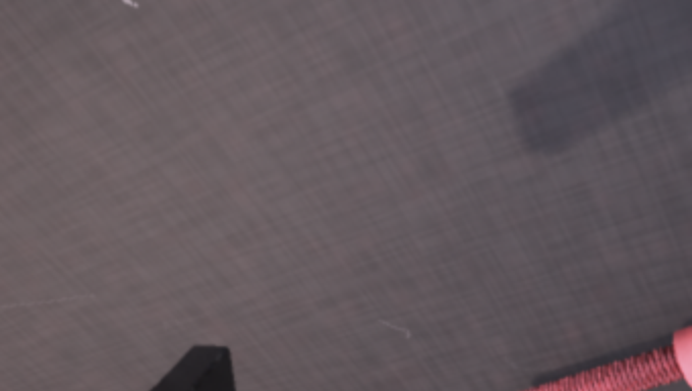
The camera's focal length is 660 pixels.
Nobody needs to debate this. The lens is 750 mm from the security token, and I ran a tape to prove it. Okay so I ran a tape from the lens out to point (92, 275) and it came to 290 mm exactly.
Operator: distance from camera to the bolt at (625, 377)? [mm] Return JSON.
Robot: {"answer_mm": 212}
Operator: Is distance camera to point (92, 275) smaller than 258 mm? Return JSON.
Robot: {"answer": false}
